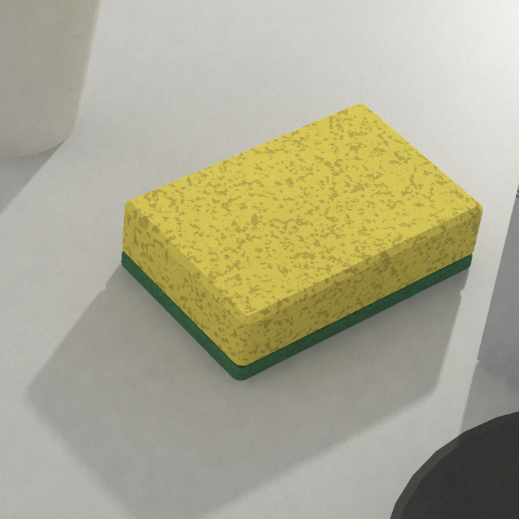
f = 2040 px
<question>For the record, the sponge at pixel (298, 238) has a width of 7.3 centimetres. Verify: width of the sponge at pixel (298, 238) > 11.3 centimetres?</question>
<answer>Nope.</answer>
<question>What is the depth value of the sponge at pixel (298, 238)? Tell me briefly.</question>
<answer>67.7 centimetres from the camera.</answer>
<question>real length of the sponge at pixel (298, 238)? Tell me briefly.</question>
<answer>10.8 centimetres end to end.</answer>
